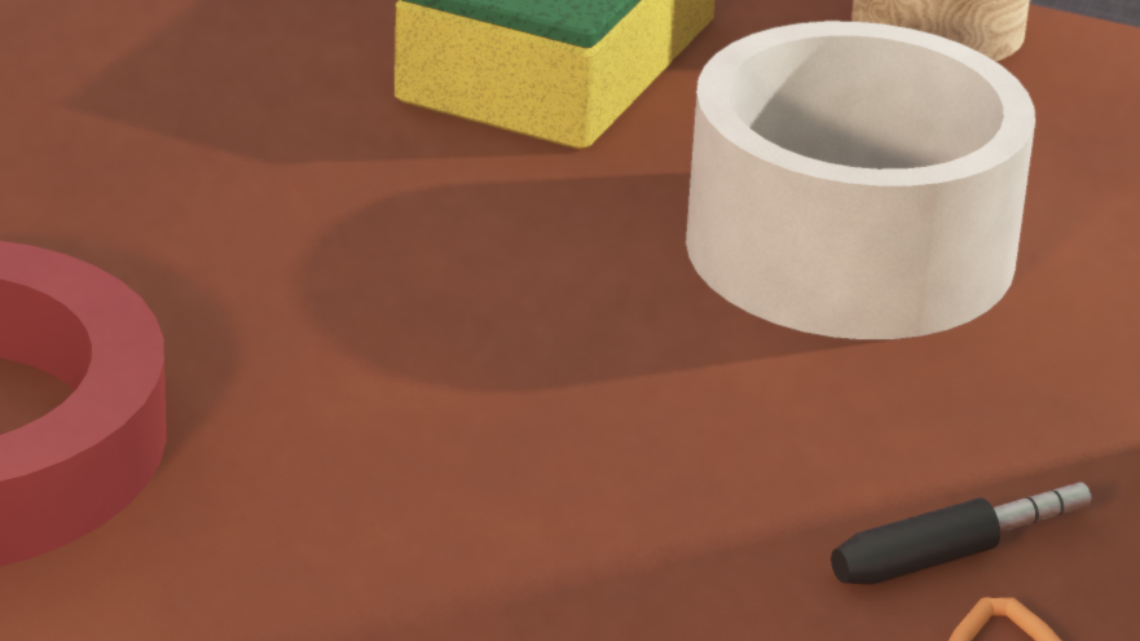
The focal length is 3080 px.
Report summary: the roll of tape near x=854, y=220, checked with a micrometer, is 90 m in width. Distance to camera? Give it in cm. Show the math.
90 m can't be right, so I'll go by the picture.
Real size ≈ 9.0 cm
Edge pixels: (692, 166), (1023, 194)
Apparent size = √((1023 − 692)² + (194 − 166)²) = 332 px
Distance = focal length × real size / apparent size = 3080 × 9.0 / 332 = 83.5 cm
